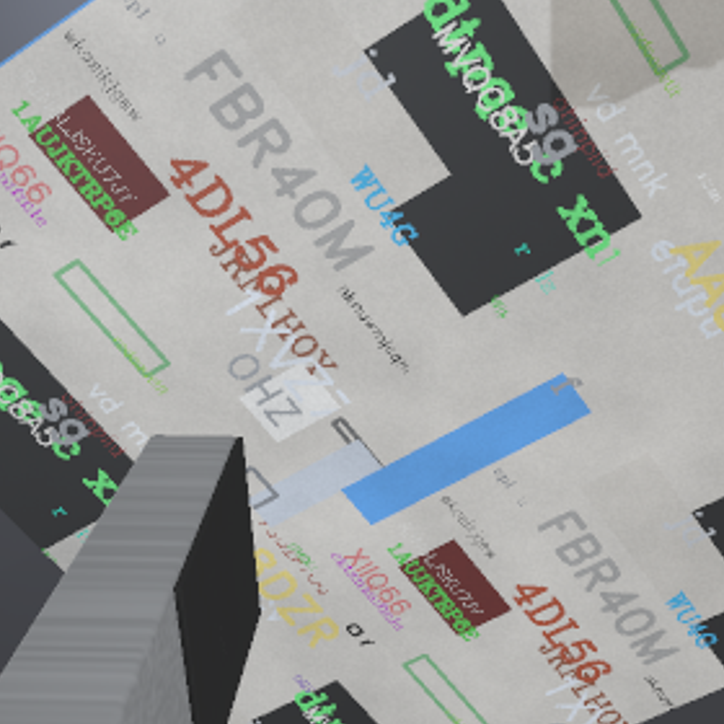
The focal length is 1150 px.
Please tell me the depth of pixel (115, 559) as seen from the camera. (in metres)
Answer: 0.103 metres
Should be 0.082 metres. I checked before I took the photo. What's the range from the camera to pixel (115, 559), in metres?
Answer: 0.082 metres
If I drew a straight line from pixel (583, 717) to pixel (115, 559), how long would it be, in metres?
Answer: 0.17 metres
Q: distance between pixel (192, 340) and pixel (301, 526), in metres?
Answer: 0.041 metres
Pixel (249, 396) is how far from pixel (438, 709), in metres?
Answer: 0.078 metres
